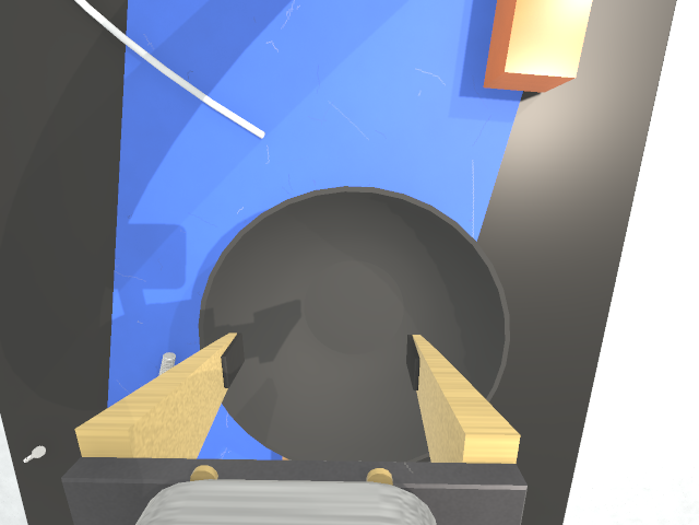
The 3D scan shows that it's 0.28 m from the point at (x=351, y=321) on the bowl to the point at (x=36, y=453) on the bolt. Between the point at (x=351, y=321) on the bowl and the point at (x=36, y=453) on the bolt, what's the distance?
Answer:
Measured in 3D, the distance from the point at (x=351, y=321) on the bowl to the point at (x=36, y=453) on the bolt is 0.28 m.
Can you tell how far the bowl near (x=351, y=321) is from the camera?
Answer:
The z-distance from the camera to the bowl near (x=351, y=321) is 0.244 m.
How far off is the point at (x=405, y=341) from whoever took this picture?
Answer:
Relative to the camera, the point at (x=405, y=341) sits at a depth of 0.245 m.
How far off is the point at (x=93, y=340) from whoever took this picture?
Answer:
The point at (x=93, y=340) has a depth from the camera of 0.259 m.
